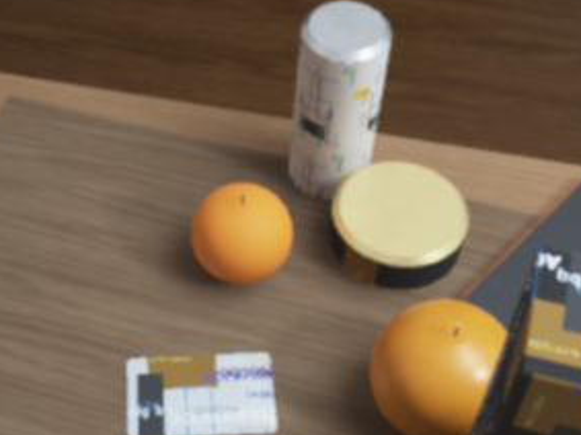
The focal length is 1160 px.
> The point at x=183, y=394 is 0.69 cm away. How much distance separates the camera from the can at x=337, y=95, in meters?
Approx. 0.709 metres
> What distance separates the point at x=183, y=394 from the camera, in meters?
0.69 cm can't be right. It looks like about 0.687 metres.
